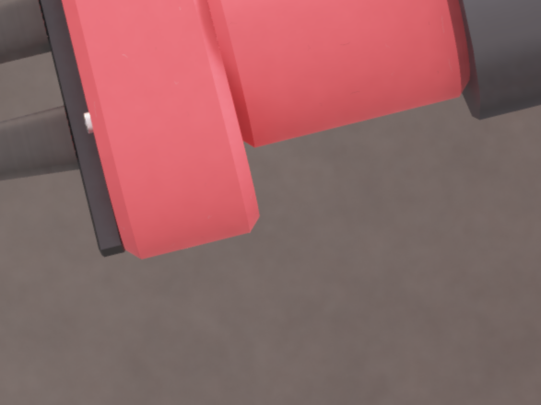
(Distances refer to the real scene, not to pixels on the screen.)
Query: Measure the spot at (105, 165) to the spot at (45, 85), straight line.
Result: 56.1 inches
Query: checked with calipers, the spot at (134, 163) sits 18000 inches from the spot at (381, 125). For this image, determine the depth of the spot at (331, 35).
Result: 26.9 inches
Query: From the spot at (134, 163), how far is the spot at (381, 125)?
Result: 18000 inches can't be right. It looks like about 55.7 inches.
